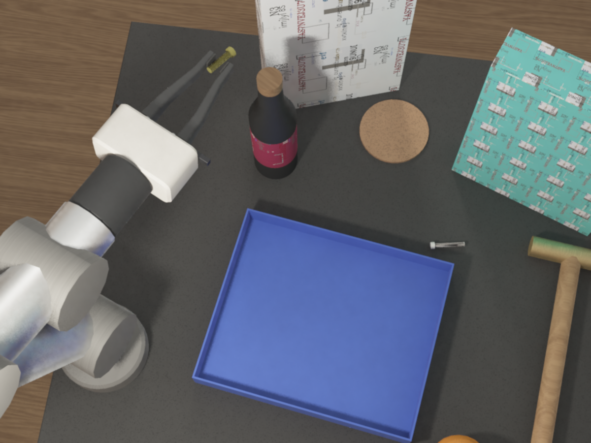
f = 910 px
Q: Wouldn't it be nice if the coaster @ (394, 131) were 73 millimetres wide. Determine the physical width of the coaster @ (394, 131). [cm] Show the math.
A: Depth ≈ 127.3 cm
Opposite edges: (359, 131), (428, 131)
Size in the image = 428 − 359 = 69 px
Actual size = depth × size in the image / focal length = 127.3 × 69 / 910 = 9.7 cm
